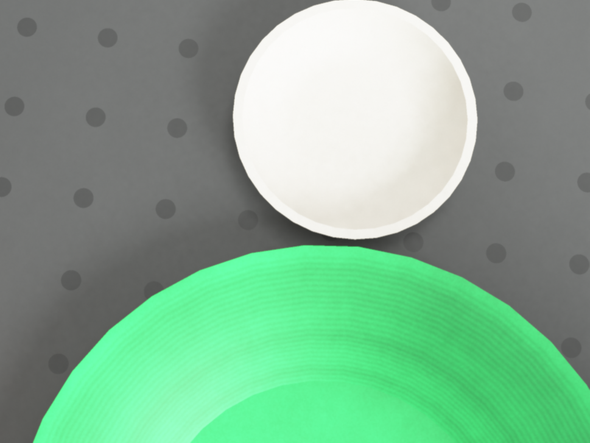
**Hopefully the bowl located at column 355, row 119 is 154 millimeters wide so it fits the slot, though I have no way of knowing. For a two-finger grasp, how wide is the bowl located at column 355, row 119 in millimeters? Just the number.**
78

